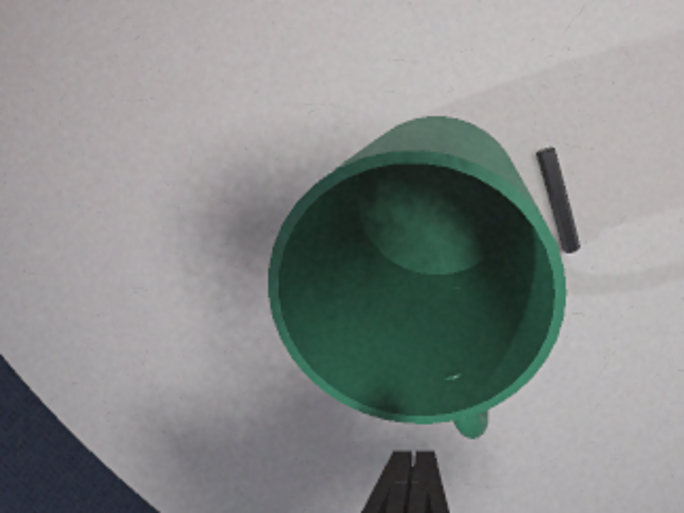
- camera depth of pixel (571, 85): 19.5cm.
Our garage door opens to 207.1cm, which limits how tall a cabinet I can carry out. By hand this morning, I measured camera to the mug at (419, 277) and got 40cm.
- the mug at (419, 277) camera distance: 40cm.
